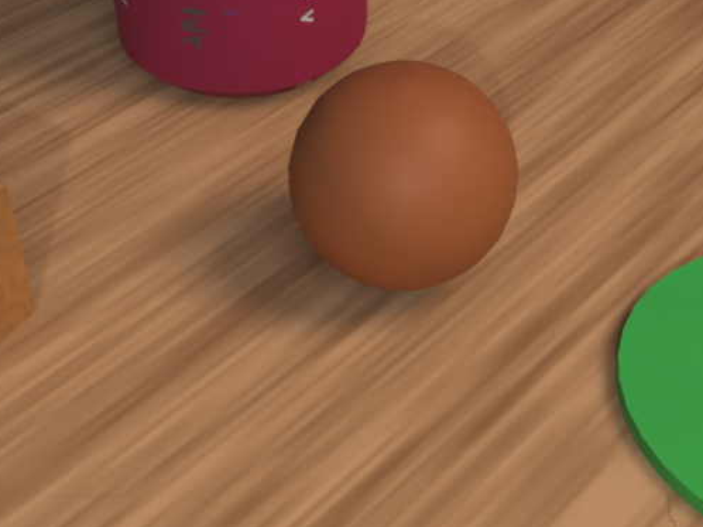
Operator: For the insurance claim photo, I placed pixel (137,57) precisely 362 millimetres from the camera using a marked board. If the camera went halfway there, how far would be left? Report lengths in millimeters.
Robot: 181 millimetres
